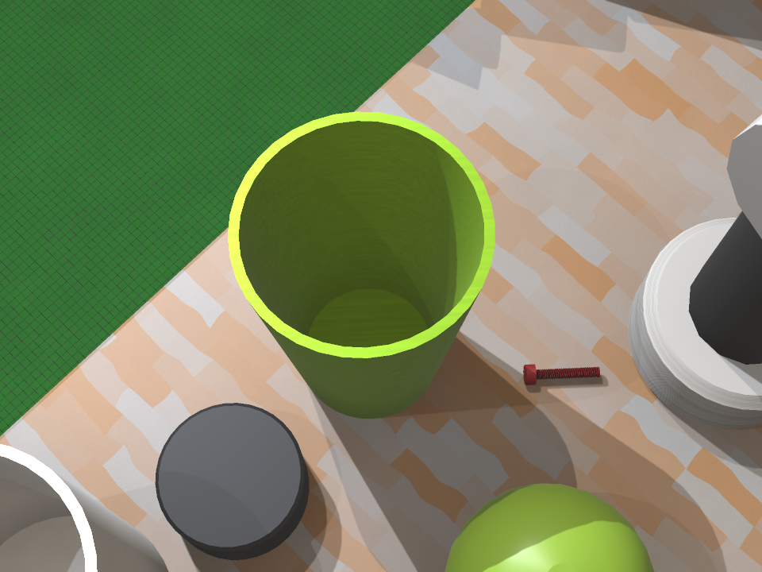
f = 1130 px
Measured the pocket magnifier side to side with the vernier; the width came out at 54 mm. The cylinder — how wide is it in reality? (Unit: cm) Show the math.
Distance from the camera ~ 38.7 cm
Edge pixels: (174, 431), (294, 529)
Size in pixels = sqrt((294 - 174)**2 + (529 - 431)**2) = 155 px
Real size = distance from the camera * size in pixels / focal length = 38.7 * 155 / 1130 = 5.3 cm
